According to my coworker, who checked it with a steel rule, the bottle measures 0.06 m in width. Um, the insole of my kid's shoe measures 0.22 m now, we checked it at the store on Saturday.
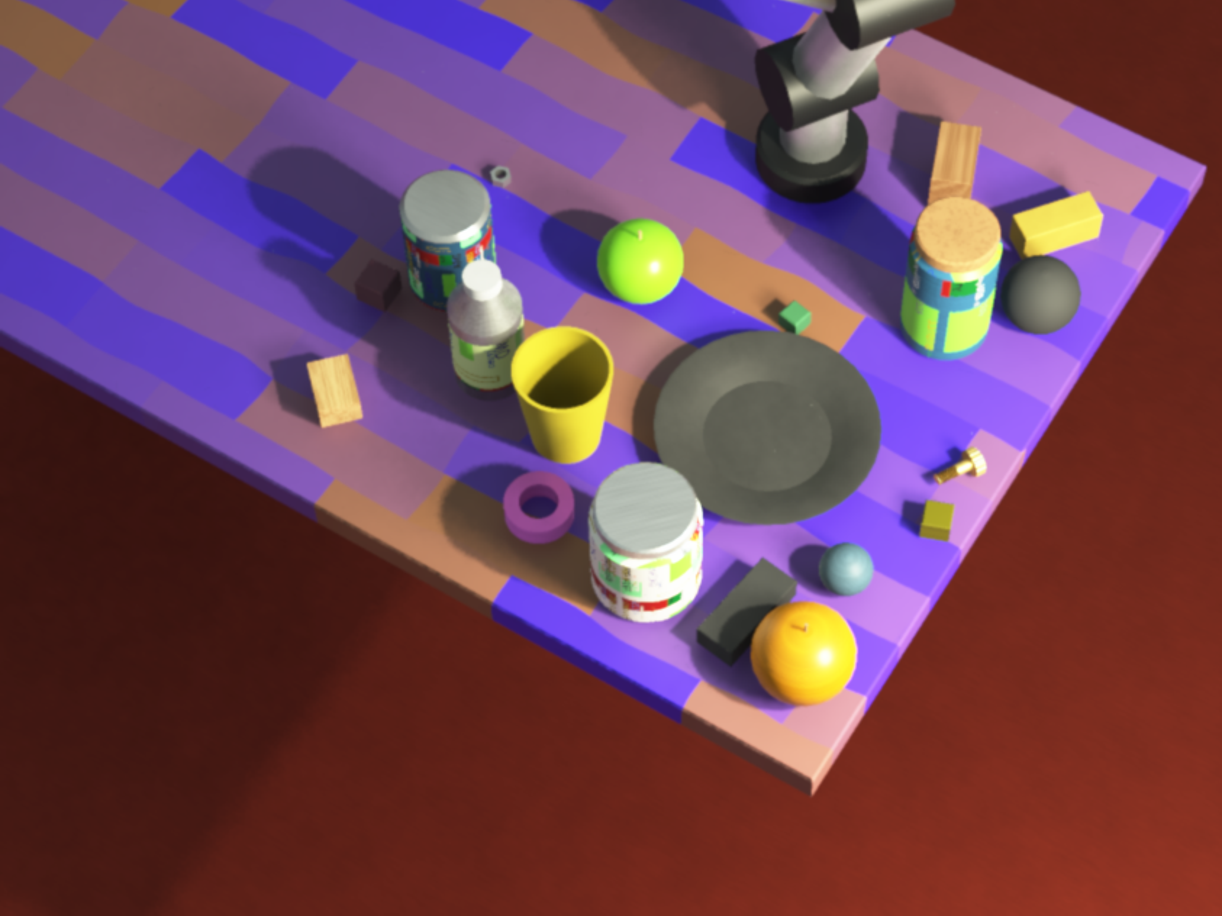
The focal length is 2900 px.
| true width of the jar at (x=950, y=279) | 0.07 m |
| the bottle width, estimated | 0.06 m |
